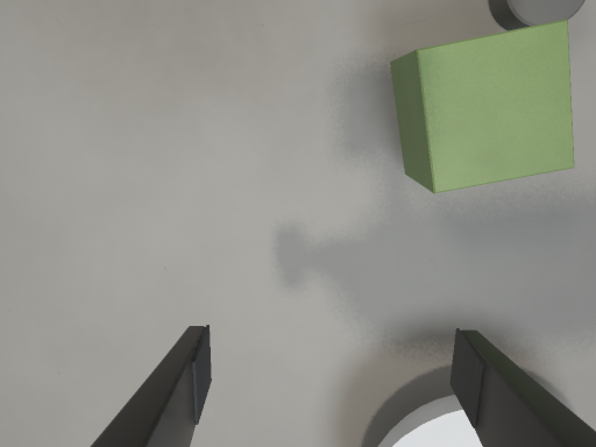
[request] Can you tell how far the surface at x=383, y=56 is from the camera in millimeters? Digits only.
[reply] 222
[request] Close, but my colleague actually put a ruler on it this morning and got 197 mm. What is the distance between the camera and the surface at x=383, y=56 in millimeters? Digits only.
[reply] 197
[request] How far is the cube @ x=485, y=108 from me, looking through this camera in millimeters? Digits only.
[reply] 155
